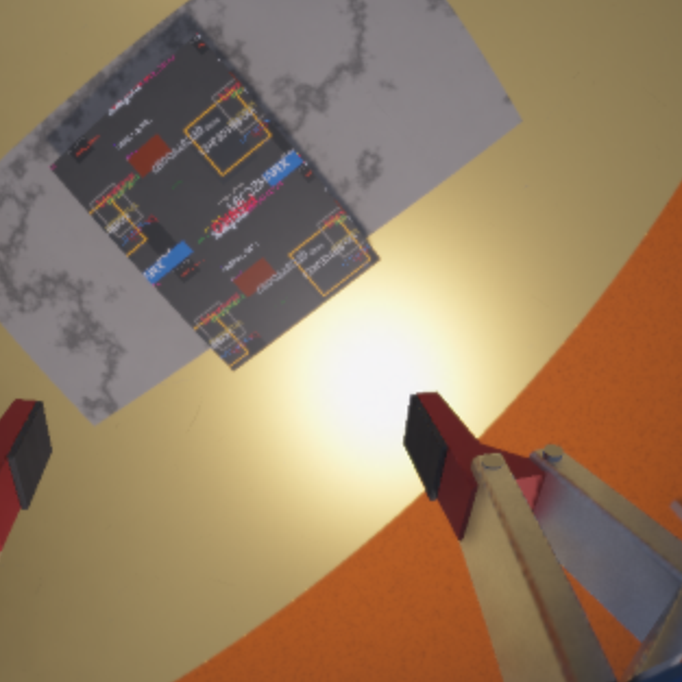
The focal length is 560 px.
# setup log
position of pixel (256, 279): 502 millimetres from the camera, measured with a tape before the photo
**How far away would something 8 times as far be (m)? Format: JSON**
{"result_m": 4.016}

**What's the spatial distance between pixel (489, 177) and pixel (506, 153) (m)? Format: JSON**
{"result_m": 0.031}

